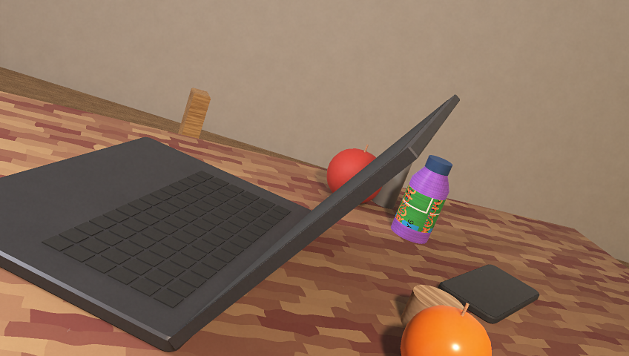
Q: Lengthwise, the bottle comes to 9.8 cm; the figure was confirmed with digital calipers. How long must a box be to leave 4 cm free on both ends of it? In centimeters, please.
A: That would be 17.8 cm.
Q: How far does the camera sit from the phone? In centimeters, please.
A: The depth is 64.1 cm.
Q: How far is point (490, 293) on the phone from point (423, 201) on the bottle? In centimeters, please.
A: It comes to 12.4 cm.
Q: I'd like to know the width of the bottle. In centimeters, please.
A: 4.3 cm
